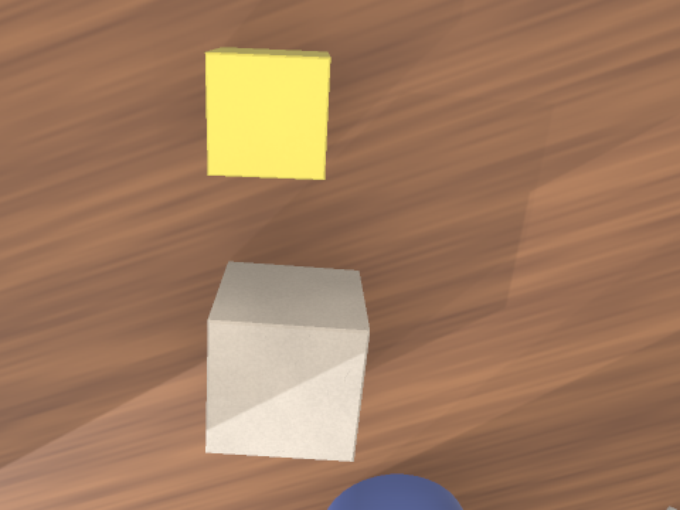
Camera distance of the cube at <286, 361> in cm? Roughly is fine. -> 15 centimeters
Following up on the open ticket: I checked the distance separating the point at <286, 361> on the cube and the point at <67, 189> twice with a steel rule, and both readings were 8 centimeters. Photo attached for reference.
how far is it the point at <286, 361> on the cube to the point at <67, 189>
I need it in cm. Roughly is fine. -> 8 centimeters
